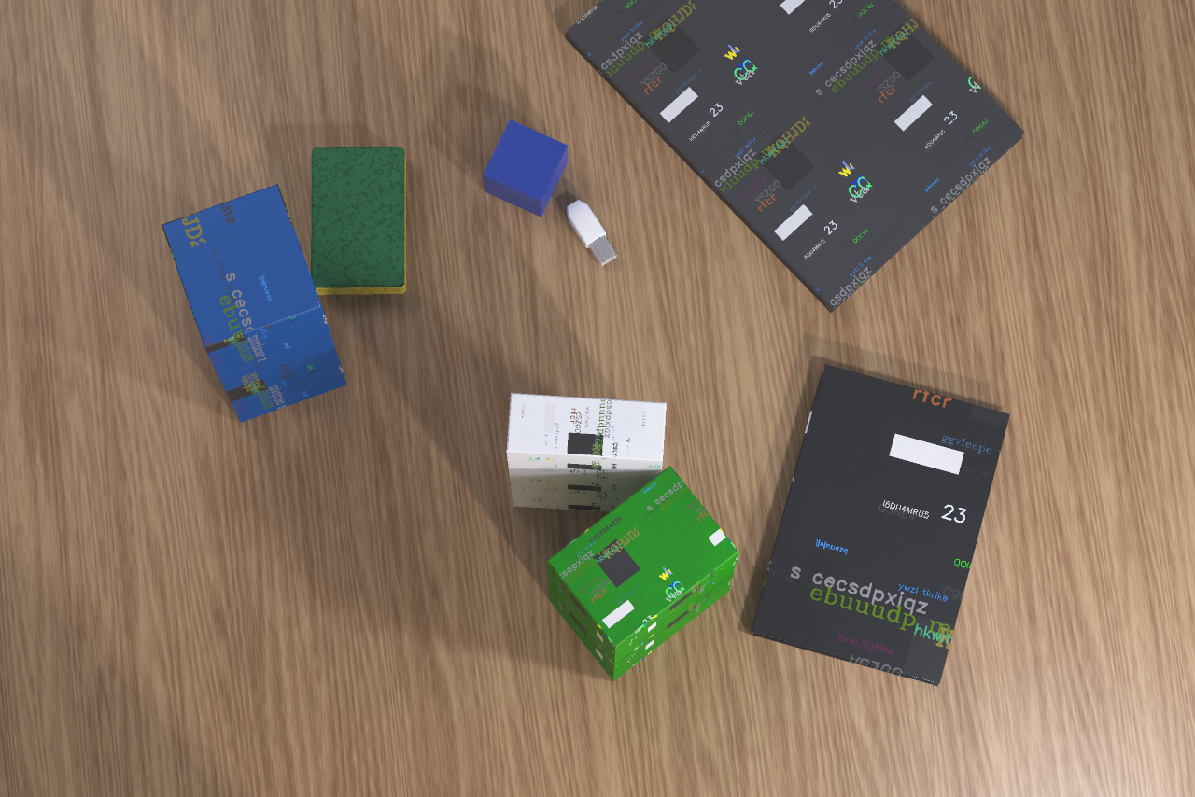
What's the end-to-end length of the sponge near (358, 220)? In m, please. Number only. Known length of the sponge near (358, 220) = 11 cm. 0.11
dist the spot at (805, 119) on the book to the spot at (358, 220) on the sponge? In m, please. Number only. 0.34
